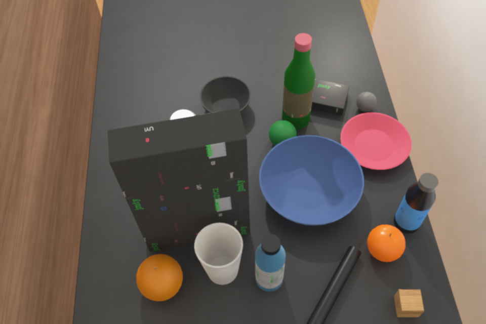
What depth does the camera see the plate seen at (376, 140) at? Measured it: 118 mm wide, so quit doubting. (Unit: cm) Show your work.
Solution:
Physical size ≈ 11.8 cm (from the question)
Edges: (355, 116), (399, 164)
Size in pixels = sqrt((399 - 355)^2 + (164 - 116)^2) = 65 px
Focal length ≈ 510 px
Depth = focal length * physical size / size in pixels = 510 * 11.8 / 65 = 92.6 cm
